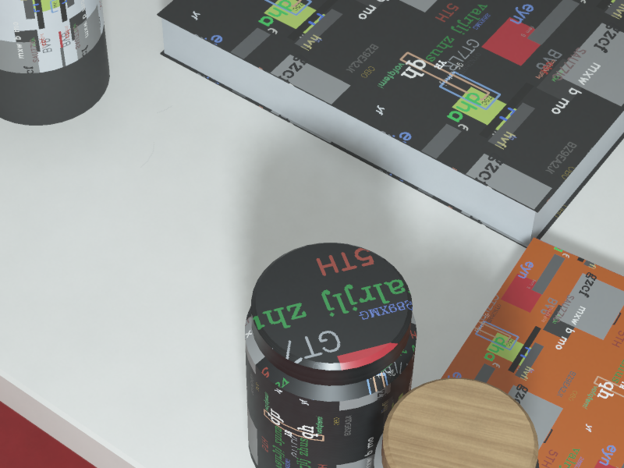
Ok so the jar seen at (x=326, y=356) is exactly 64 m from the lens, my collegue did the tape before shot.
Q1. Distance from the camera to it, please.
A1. That 64 m doesn't fit this picture. I'd estimate 64.5 cm.

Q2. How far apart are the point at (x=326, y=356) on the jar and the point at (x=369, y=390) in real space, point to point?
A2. 2.6 cm

